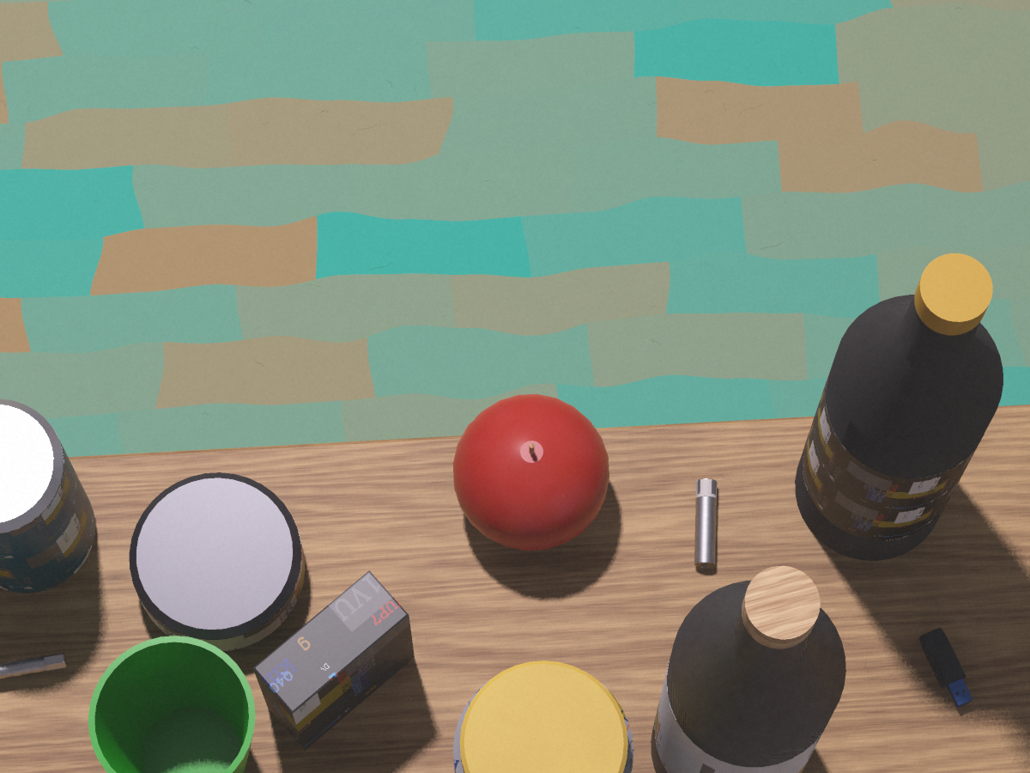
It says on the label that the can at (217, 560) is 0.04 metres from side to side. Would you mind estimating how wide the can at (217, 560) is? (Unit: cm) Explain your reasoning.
Real size = 4.0 cm (given)
So the width is 4.0 cm.
